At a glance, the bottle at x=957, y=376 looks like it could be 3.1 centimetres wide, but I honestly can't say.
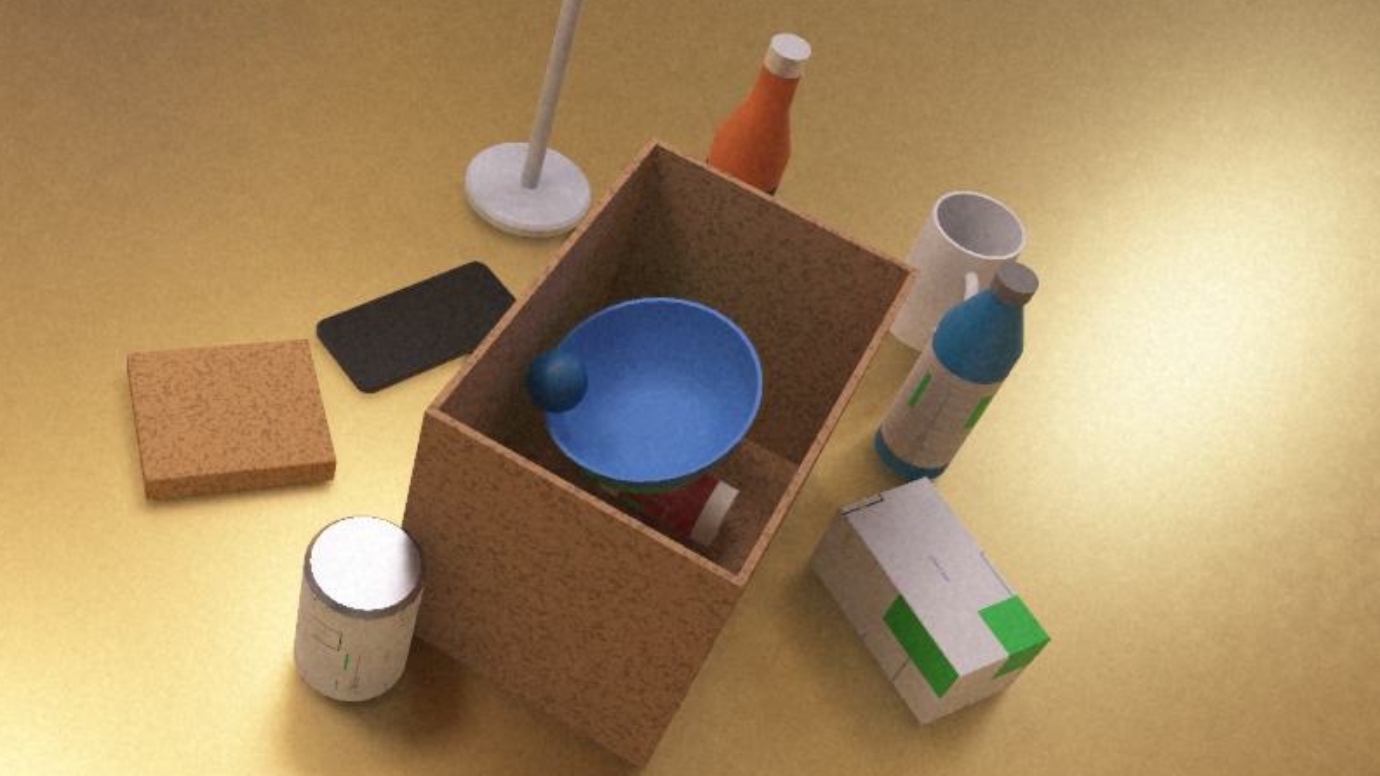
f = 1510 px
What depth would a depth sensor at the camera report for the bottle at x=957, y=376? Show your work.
Real span: about 5.9 cm
Endpoints: (926, 345), (995, 391)
Apparent span = sqrt((995 - 926)^2 + (391 - 345)^2) = 83 px
Depth = focal length * real span / apparent span = 1510 * 5.9 / 83 = 107.3 cm
